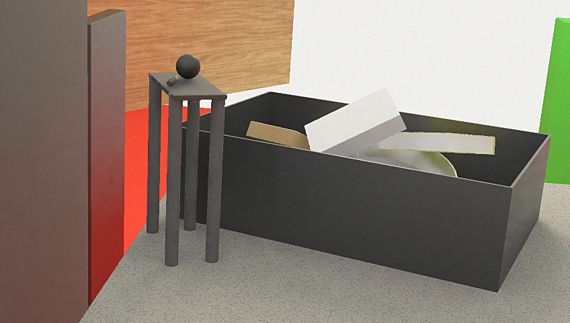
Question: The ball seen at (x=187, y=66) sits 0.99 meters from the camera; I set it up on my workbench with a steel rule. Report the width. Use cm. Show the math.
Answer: Depth = 99.0 cm, as given
Endpoints: (175, 66), (199, 66)
Apparent size = 199 − 175 = 24 px
Focal length ≈ 840 px
True size = depth × apparent size ÷ focal length = 99.0 × 24 ÷ 840 = 2.8 cm
